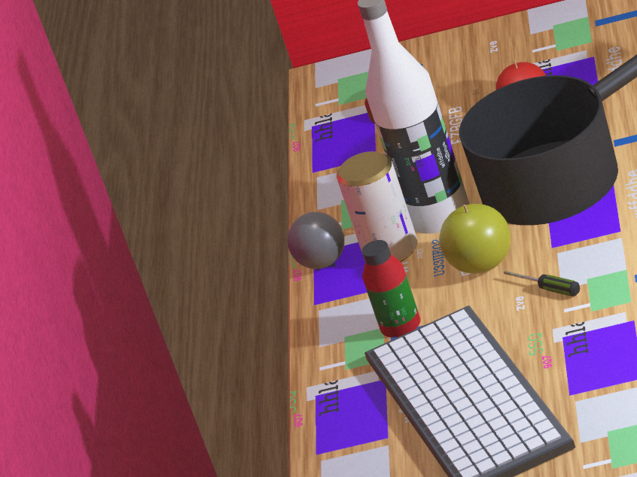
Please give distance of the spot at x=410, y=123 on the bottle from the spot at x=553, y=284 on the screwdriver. 26 cm
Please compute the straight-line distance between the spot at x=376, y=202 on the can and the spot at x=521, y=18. 52 cm
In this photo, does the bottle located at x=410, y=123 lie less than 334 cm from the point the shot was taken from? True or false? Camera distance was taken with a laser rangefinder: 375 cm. false
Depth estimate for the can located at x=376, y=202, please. 375 cm
